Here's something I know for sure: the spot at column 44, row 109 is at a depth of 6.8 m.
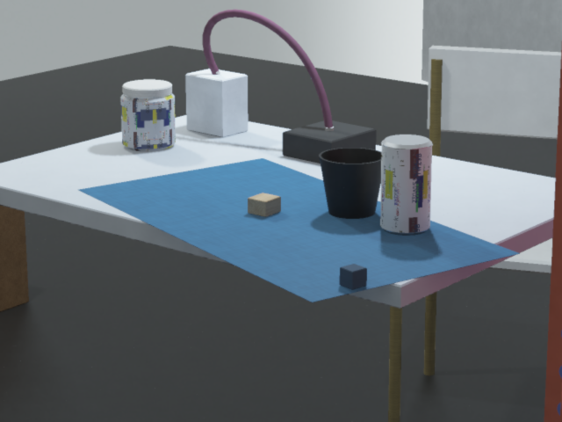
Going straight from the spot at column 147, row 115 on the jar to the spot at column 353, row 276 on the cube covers 0.7 m.
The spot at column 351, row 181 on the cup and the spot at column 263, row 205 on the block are 0.12 m apart.
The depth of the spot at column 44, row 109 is 6.8 m.
